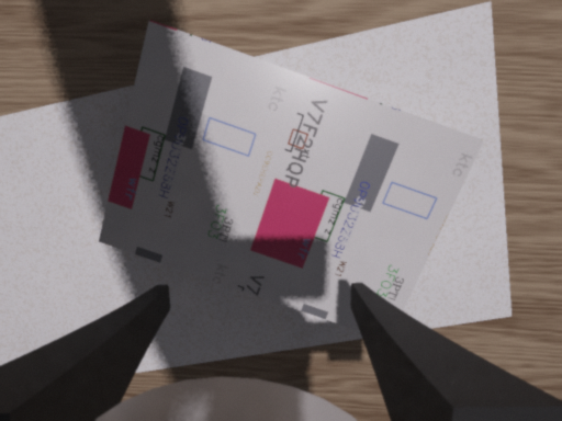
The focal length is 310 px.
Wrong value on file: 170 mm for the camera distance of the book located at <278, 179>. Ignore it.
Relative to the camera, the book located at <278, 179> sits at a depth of 175 mm.
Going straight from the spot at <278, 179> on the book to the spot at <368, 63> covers 90 mm.
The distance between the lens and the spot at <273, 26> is 184 mm.
